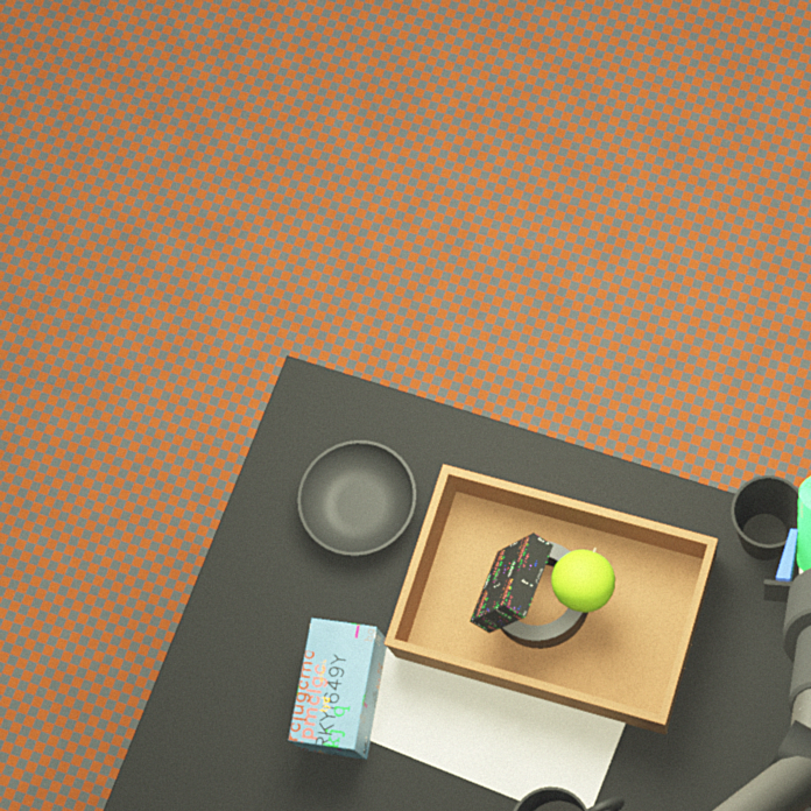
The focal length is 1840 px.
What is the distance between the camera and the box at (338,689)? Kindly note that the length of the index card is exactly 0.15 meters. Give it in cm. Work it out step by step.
Real size ≈ 13.4 cm
Endpoints: (326, 753), (350, 623)
Size in pixels = sqrt((350 - 326)^2 + (753 - 623)^2) = 132 px
Distance = focal length * real size / size in pixels = 1840 * 13.4 / 132 = 186.8 cm
